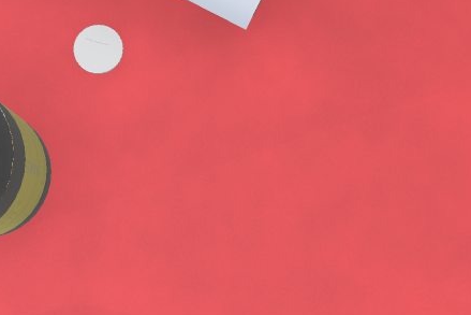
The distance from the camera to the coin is 12.8in.
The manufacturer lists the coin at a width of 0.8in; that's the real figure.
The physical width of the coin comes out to 0.8in.
